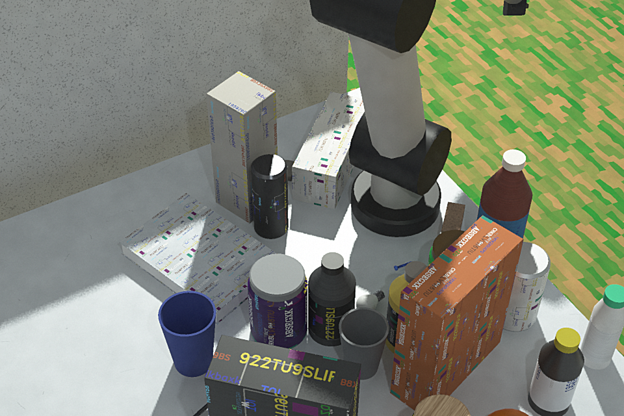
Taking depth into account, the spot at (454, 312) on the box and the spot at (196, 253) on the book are 0.452 metres apart.
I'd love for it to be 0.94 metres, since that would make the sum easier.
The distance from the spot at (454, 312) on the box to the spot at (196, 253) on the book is 0.452 metres.
